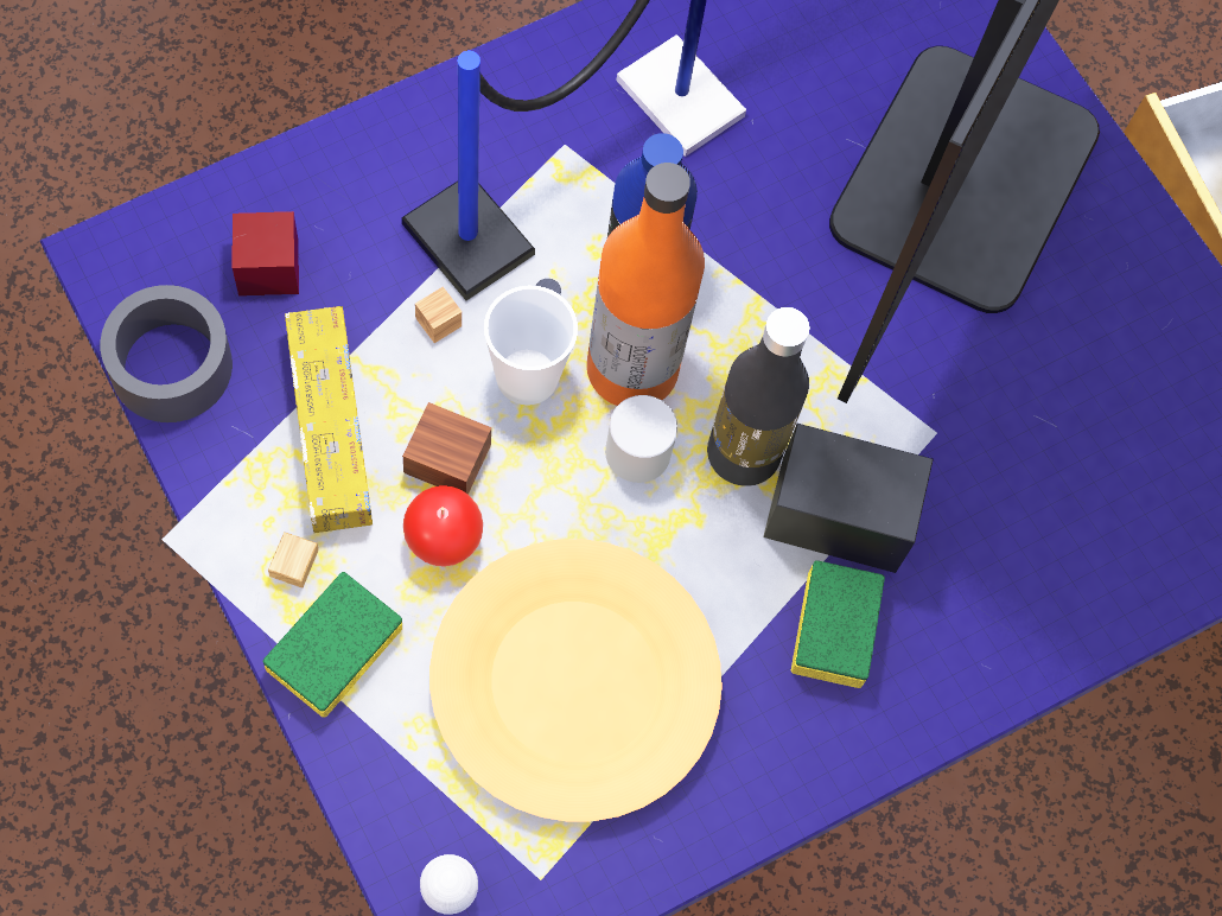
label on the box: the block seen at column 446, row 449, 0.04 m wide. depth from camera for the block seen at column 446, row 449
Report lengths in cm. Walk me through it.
Real size = 4.0 cm (from the question)
Edges: (411, 436), (481, 463)
Size in the image = sqrt((481 - 411)^2 + (463 - 436)^2) = 75 px
Focal length ≈ 1990 px
Distance = focal length * real size / size in the image = 1990 * 4.0 / 75 = 106.1 cm
